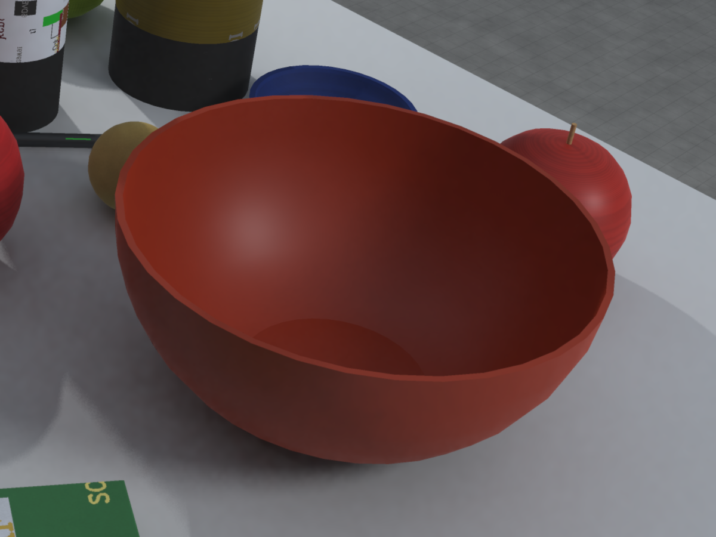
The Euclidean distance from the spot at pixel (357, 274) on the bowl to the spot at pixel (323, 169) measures 4.9 cm.
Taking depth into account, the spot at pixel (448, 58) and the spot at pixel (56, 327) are 181.6 cm apart.
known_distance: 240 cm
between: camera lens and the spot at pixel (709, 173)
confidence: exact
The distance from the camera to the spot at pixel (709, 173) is 240 cm.
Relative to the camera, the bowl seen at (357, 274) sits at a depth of 77.1 cm.
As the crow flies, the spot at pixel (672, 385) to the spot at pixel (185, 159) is 24.8 cm.
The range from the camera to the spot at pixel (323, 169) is 77.1 cm.
